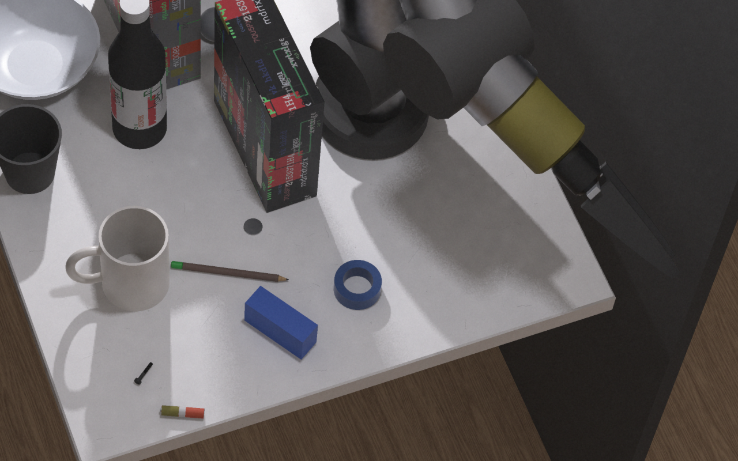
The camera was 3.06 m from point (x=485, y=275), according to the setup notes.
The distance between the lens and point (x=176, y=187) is 3.1 m.
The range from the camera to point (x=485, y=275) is 3.06 m.
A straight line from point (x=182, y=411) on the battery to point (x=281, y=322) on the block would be 0.17 m long.
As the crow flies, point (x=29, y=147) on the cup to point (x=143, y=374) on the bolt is 0.37 m.
